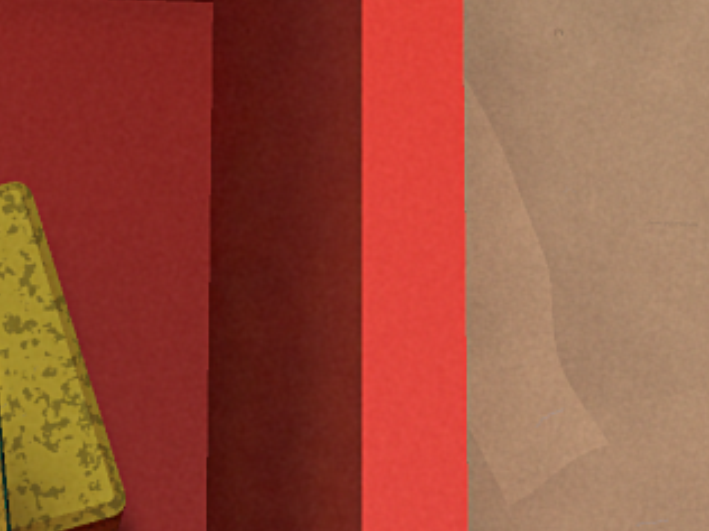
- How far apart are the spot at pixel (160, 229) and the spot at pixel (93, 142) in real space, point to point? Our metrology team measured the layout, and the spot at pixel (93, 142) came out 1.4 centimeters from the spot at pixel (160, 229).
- 1.4 centimeters
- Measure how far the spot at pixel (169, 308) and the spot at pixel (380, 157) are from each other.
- around 15.9 centimeters
